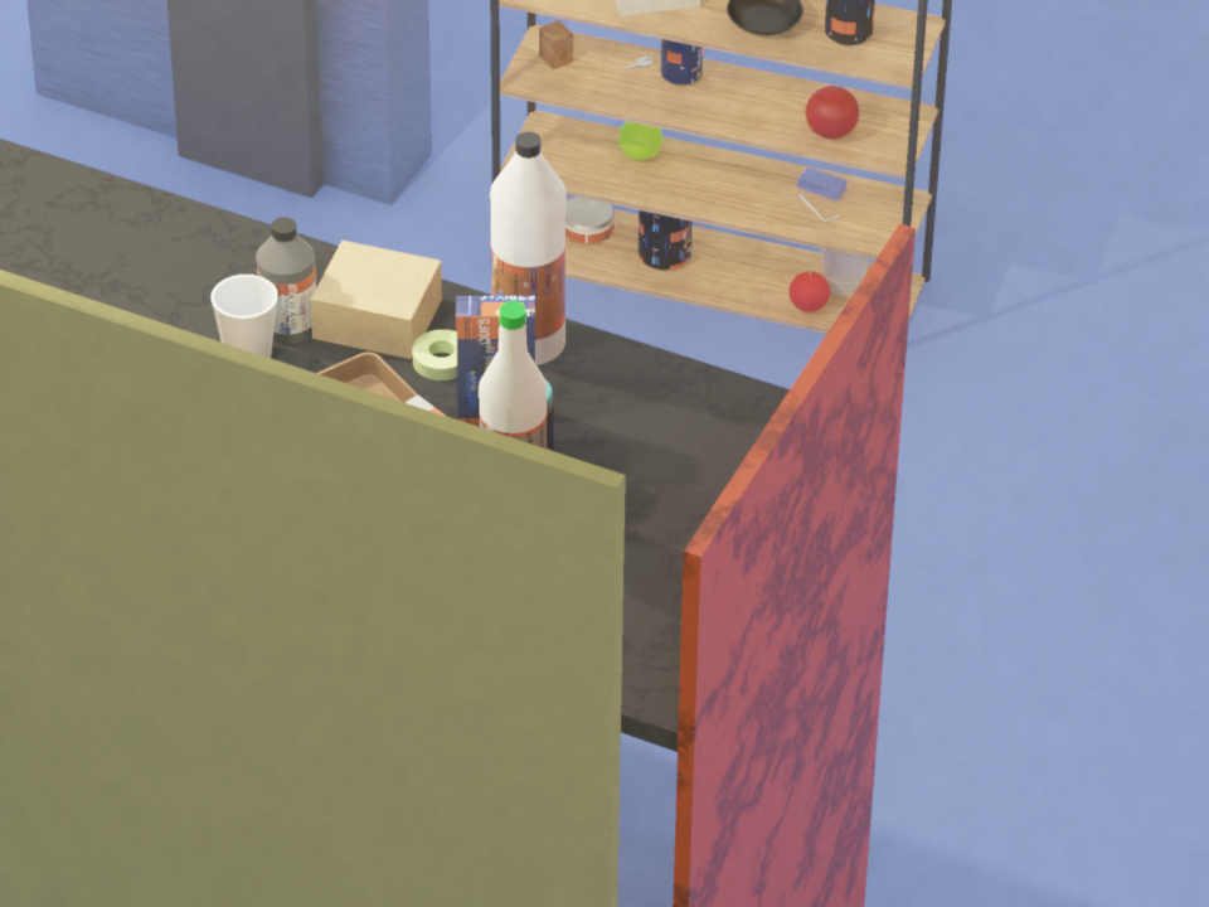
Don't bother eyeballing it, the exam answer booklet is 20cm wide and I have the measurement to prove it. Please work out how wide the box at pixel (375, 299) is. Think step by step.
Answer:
Distance ≈ 526.5 cm
Endpoints: (317, 287), (434, 311)
Size in pixels = √((434 − 317)² + (311 − 287)²) = 119 px
Focal length ≈ 4380 px
Actual size = distance × size in pixels ÷ focal length = 526.5 × 119 ÷ 4380 = 14.3 cm
